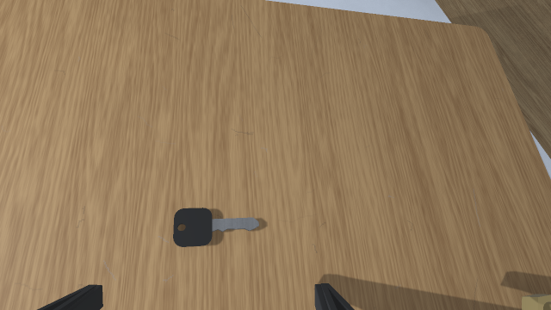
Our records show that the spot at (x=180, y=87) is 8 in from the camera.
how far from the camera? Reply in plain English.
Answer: That's given as 8 in.
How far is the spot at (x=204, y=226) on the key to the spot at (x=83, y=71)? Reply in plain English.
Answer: 5 in
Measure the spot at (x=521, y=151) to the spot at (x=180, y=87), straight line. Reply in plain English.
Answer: 10.5 in
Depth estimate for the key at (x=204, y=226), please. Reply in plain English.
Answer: The depth is 6.7 in.
